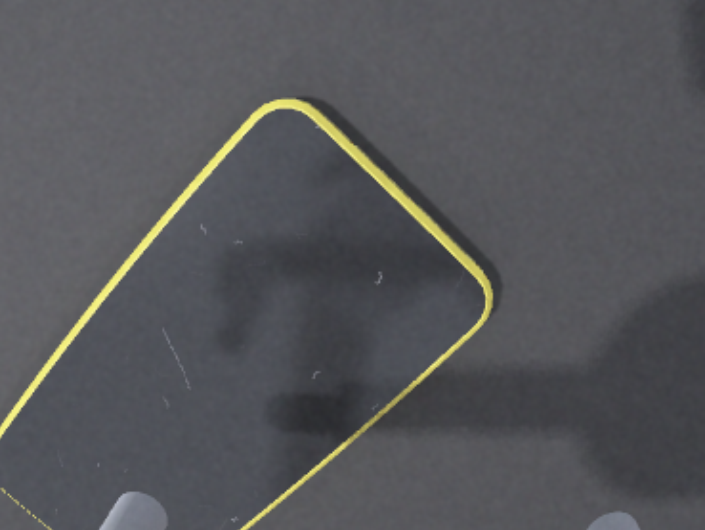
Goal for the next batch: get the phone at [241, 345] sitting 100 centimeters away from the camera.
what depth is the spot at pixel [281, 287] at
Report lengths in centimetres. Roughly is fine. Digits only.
15
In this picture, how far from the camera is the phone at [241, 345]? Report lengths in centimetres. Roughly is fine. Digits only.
15
